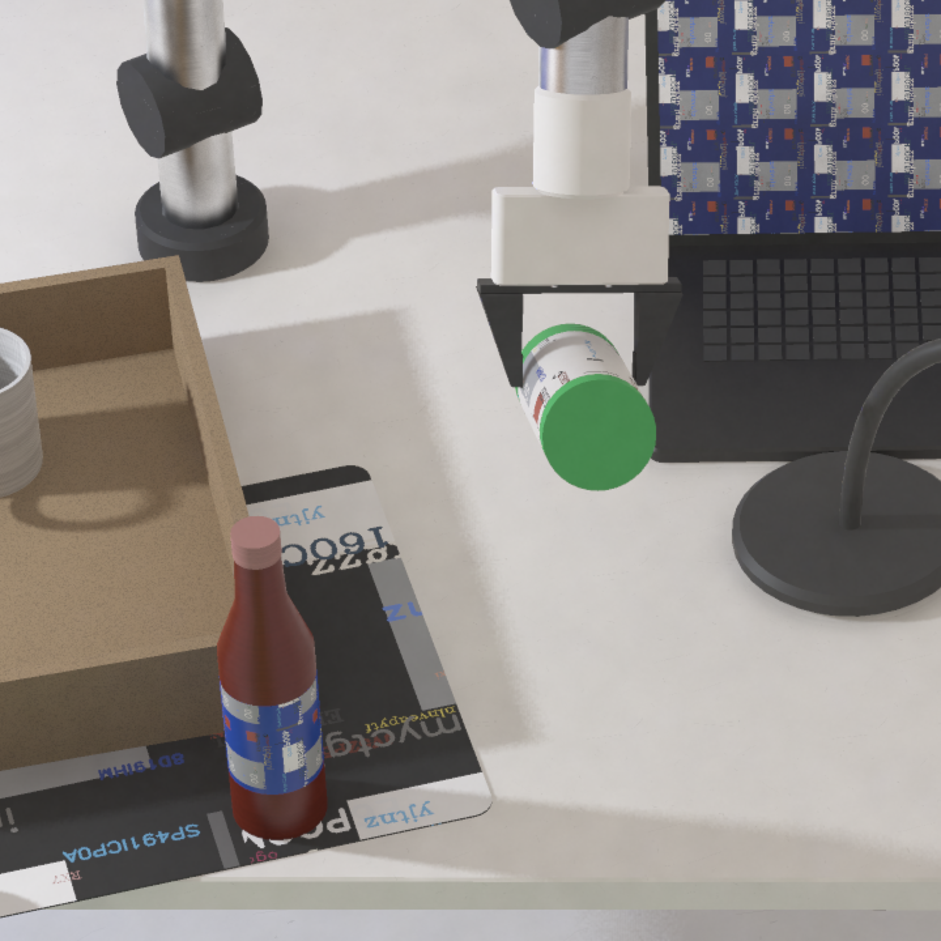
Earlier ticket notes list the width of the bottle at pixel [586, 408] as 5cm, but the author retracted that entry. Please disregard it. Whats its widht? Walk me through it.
Distance ≈ 332.1 cm
Edges: (535, 431), (634, 381)
Span in pixels = sqrt((634 - 535)^2 + (431 - 381)^2) = 111 px
Focal length ≈ 5500 px
True span = distance * span in pixels / focal length = 332.1 * 111 / 5500 = 6.7 cm
